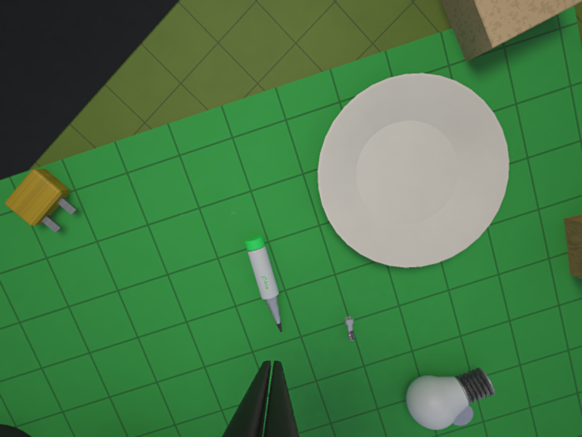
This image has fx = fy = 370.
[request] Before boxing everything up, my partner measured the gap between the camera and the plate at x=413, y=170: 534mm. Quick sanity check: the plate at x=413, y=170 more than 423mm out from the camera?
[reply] yes
